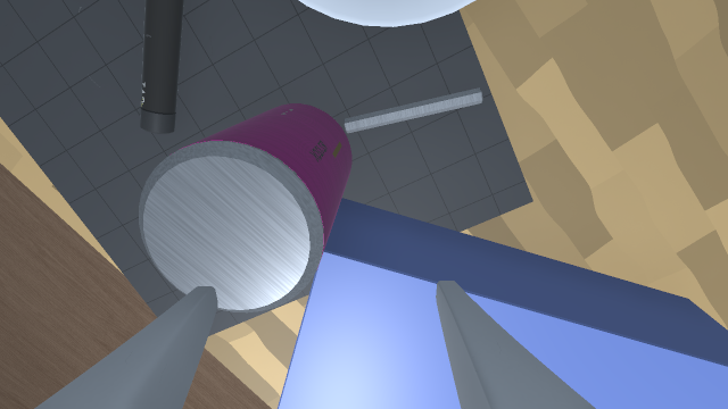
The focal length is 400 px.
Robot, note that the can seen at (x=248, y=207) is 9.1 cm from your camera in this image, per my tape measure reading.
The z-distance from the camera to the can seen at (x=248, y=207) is 9.1 cm.
